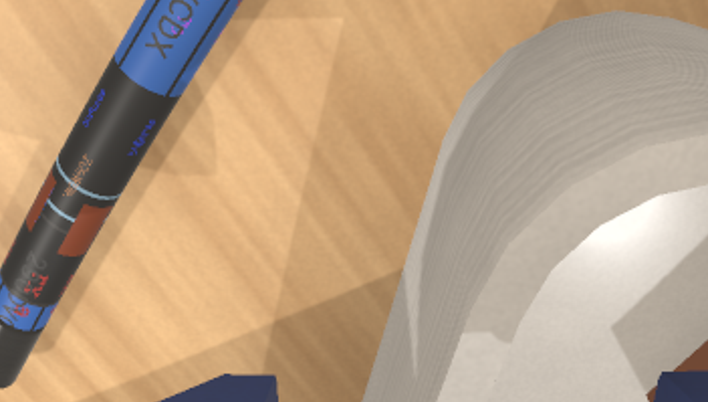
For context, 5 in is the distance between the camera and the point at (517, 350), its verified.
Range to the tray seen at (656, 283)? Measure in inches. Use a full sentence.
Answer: The z-distance from the camera to the tray seen at (656, 283) is 5 in.
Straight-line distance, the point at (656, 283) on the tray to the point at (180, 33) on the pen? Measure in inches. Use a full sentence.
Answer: As the crow flies, the point at (656, 283) on the tray to the point at (180, 33) on the pen is 3 in.
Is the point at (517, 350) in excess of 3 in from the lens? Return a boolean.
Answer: True
